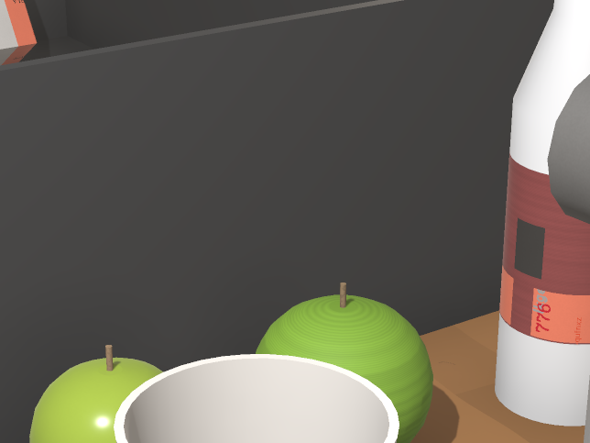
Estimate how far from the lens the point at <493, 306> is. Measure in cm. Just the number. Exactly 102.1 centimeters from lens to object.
102.1
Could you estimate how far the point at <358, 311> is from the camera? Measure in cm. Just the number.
80.9
